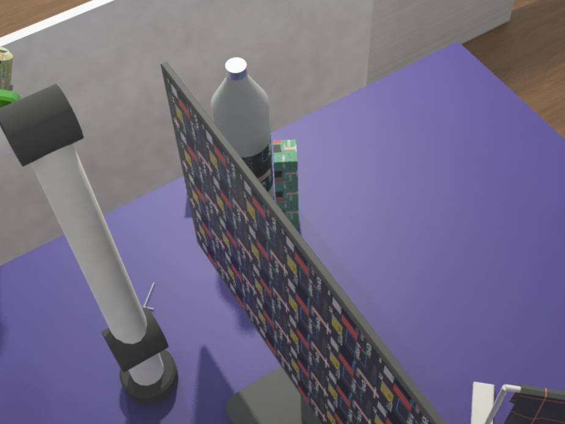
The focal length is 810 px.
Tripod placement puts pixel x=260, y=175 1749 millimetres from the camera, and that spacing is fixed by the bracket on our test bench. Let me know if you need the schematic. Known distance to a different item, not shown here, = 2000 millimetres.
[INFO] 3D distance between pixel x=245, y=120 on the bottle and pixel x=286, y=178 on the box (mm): 157
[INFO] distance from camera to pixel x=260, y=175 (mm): 1749
